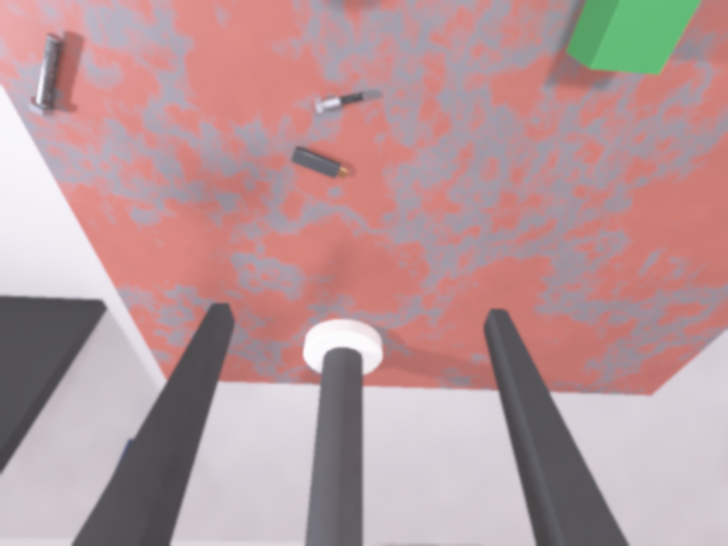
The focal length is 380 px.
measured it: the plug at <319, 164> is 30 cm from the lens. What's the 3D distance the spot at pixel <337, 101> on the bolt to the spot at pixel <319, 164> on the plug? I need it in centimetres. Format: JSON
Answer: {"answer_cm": 5.1}
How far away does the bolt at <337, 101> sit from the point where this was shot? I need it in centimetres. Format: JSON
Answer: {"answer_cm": 26.7}
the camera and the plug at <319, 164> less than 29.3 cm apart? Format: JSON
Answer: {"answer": false}
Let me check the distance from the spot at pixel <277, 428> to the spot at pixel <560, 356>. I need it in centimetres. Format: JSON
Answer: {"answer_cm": 194.9}
